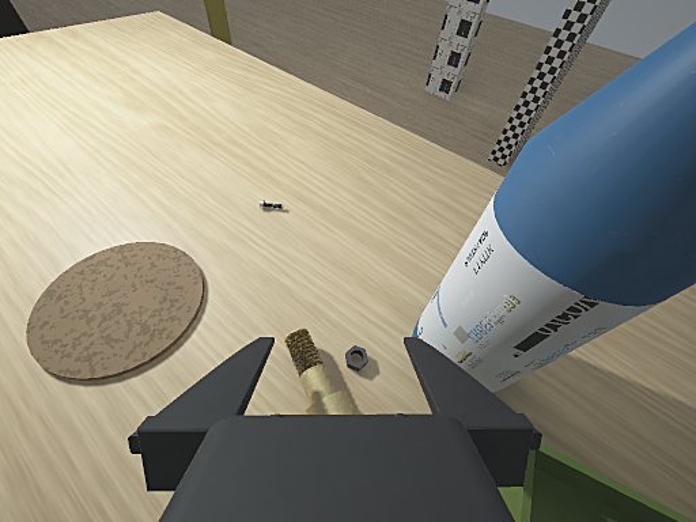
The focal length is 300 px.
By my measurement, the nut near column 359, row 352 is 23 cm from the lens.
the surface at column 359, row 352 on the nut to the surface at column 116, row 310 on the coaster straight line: 19 cm
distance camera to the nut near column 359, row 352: 23 cm
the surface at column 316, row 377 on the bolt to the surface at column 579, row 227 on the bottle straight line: 16 cm
